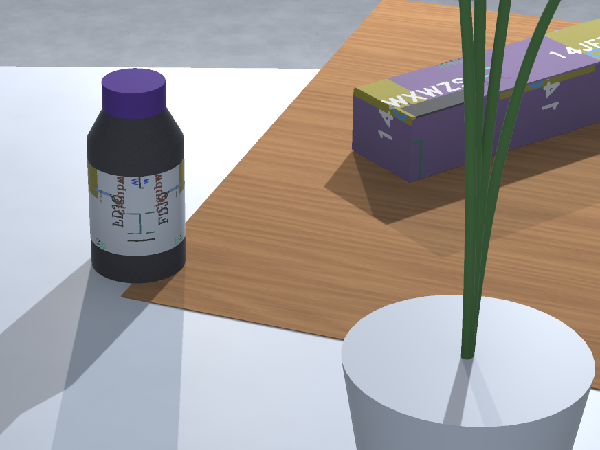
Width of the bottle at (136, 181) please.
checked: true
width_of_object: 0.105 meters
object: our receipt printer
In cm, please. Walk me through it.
Distance ≈ 89.2 cm
Endpoints: (88, 176), (184, 174)
Size in the image = √((184 - 88)² + (176 - 174)²) = 96 px
Focal length ≈ 1890 px
Actual size = distance × size in the image / focal length = 89.2 × 96 / 1890 = 4.5 cm
